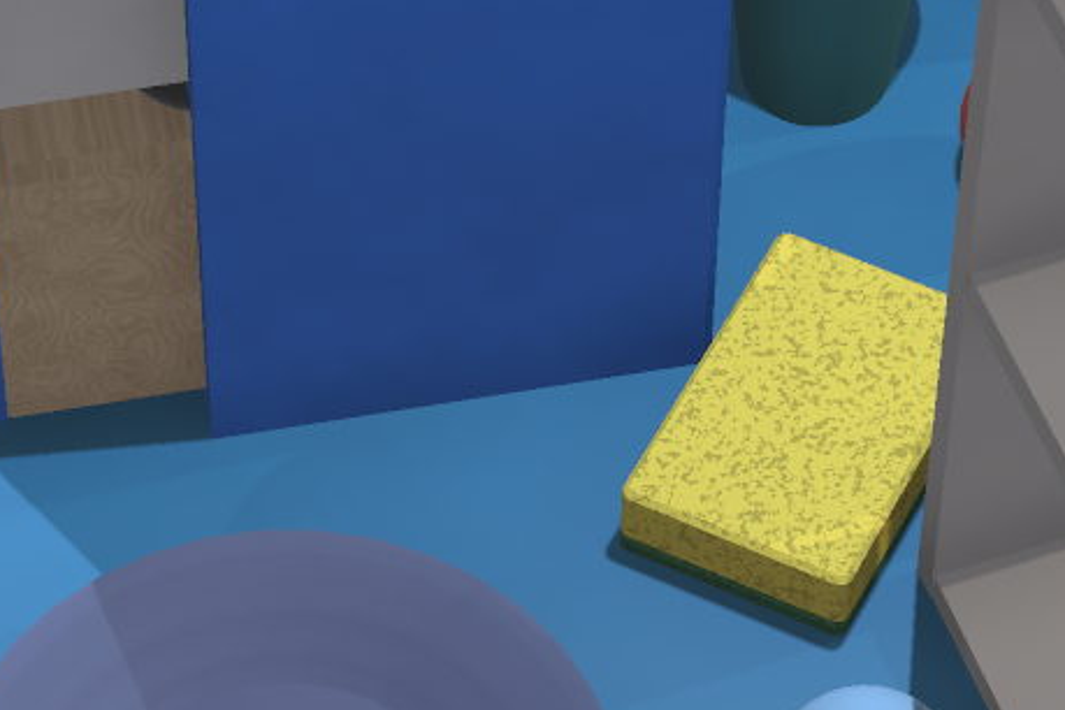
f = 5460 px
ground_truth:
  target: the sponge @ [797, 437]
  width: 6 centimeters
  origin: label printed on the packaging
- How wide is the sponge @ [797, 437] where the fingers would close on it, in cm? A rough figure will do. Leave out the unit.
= 6
